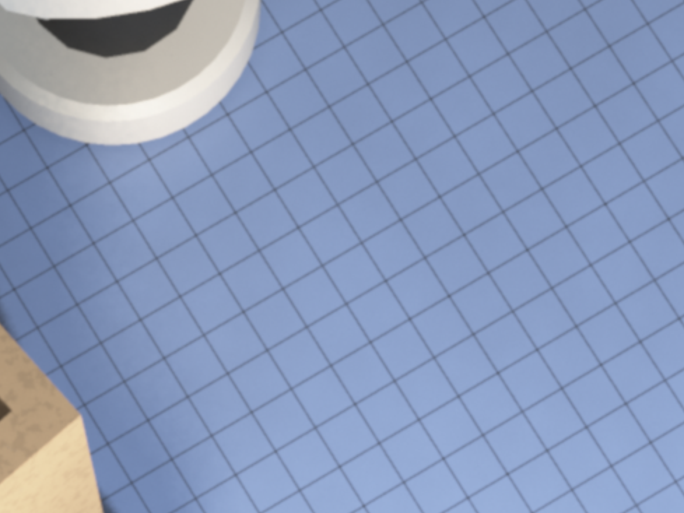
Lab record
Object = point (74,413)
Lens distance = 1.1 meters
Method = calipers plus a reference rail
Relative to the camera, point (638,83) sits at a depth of 1.383 meters.
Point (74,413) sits 1.1 meters from the camera.
